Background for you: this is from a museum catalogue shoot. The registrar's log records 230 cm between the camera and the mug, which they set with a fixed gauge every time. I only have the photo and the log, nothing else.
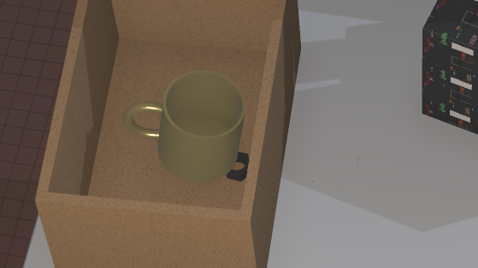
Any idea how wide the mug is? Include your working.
Depth = 230.0 cm (your figure)
Endpoints: (160, 157), (235, 84)
Size in pixels = √((235 - 160)² + (157 - 84)²) = 105 px
Focal length ≈ 2290 px
Actual size = depth · size in pixels / focal length = 230.0 · 105 / 2290 = 10.5 cm
